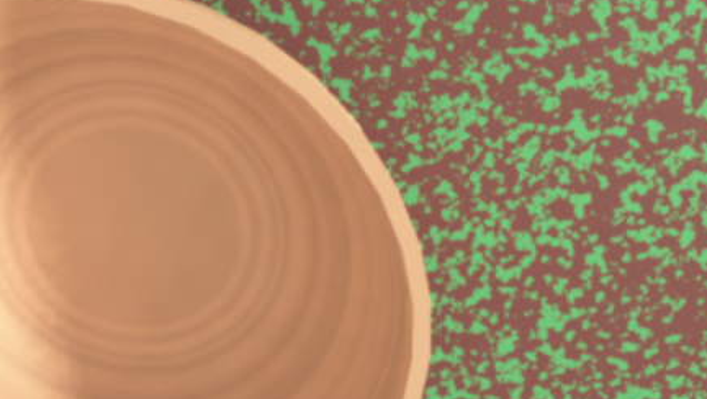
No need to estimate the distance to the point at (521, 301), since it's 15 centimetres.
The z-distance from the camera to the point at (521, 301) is 15 centimetres.
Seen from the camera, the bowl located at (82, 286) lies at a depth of 14 centimetres.
